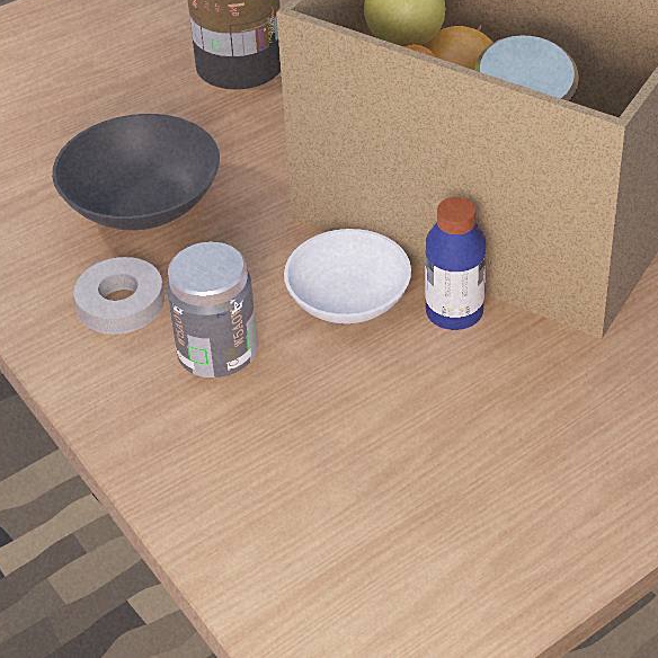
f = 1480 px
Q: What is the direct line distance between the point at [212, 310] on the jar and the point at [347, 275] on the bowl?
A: I get 165 mm.
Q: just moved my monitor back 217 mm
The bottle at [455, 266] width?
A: Something like 46 mm.
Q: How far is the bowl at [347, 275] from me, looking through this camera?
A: Close to 1251 mm.
